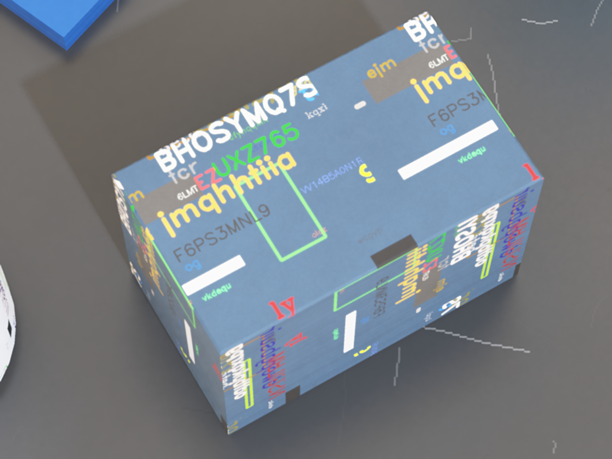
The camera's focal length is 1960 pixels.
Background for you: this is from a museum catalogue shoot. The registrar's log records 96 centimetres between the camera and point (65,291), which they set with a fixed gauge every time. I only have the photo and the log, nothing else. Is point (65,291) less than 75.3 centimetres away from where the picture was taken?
no
